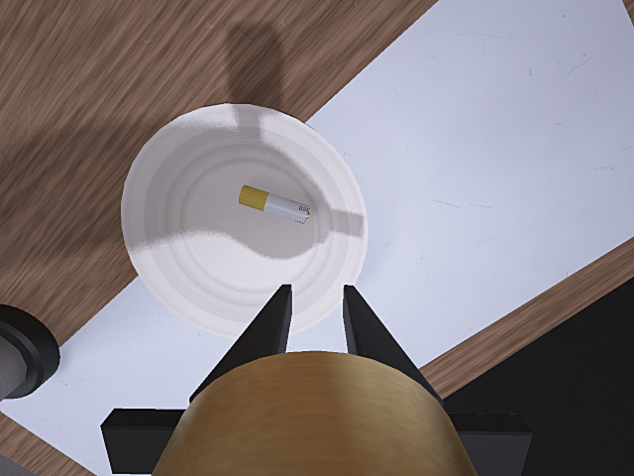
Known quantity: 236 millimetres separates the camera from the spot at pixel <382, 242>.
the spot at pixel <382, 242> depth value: 236 millimetres
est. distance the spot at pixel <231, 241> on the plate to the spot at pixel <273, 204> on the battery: 52 millimetres
